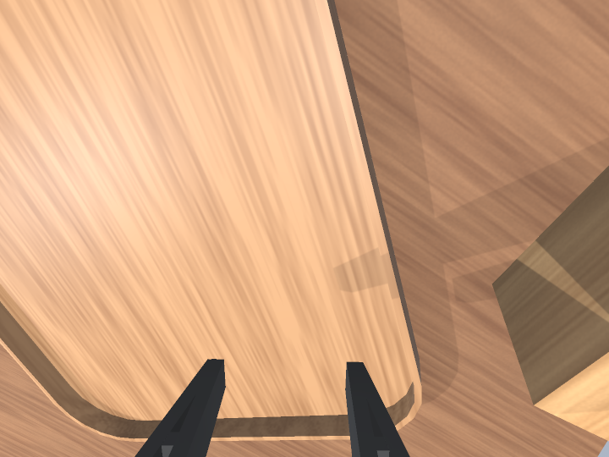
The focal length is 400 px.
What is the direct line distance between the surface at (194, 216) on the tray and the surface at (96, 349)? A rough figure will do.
9 cm

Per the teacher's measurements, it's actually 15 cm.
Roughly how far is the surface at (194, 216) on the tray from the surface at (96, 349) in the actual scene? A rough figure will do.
15 cm

